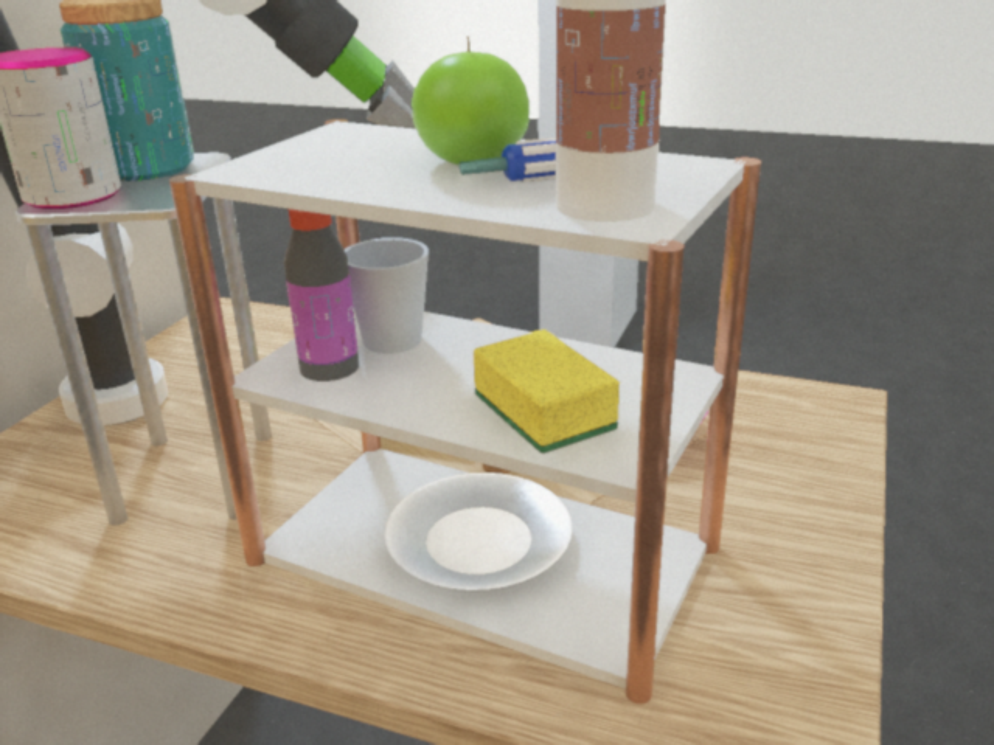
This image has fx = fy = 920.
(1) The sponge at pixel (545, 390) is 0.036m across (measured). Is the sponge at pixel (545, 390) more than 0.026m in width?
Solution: Yep
